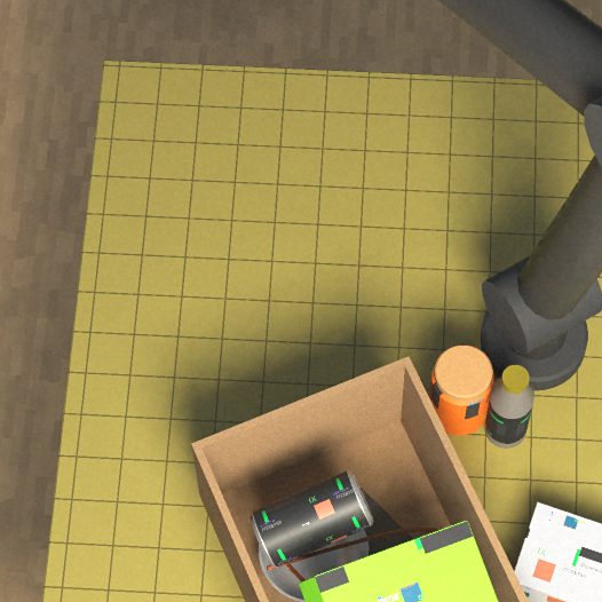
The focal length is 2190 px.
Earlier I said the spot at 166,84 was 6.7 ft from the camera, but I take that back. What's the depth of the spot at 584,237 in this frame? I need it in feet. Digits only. 7.1
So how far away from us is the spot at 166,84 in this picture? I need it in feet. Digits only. 9.1
